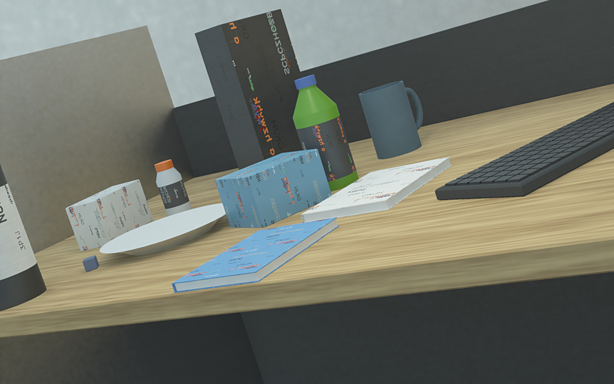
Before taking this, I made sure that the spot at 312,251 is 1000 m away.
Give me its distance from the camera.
It looks closer to 997 millimeters, so I'd double-check that 1000 m.
